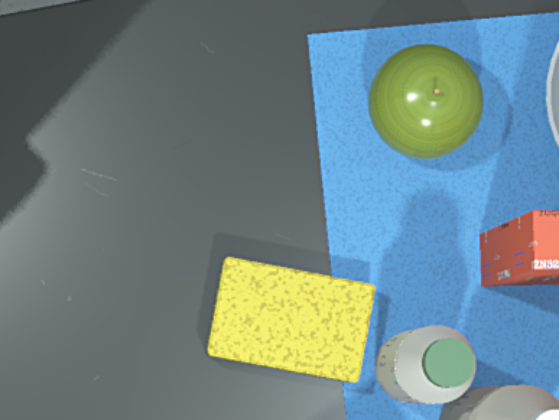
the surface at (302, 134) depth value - 139 cm
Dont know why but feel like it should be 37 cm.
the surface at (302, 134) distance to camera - 139 cm
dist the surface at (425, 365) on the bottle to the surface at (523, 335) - 18 cm
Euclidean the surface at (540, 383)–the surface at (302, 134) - 23 cm
